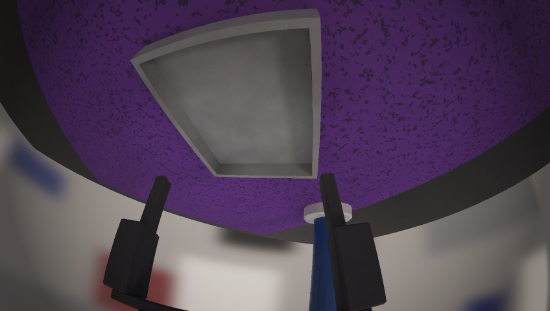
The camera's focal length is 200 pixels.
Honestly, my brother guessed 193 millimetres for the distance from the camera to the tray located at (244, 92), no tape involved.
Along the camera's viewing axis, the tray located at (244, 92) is 136 millimetres out.
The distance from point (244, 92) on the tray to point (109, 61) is 123 millimetres.
